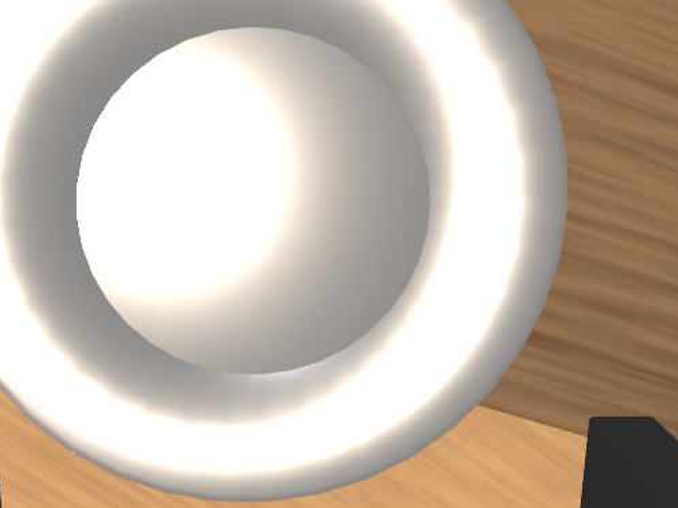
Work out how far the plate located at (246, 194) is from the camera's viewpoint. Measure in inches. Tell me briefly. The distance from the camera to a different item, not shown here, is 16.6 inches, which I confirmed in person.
11.9 inches or so.
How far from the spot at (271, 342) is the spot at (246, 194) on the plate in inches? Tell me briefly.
About 2.3 inches, straight-line.
